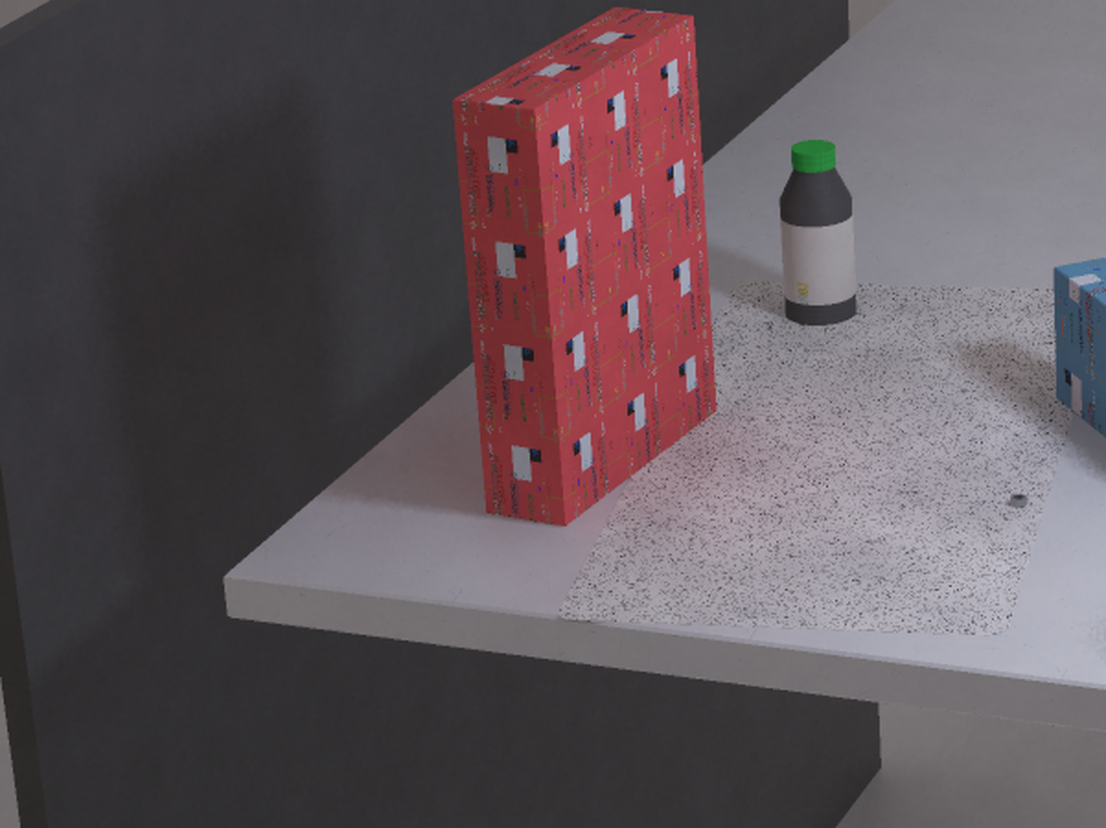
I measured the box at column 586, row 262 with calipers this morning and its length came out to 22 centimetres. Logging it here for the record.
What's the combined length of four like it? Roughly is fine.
88 centimetres
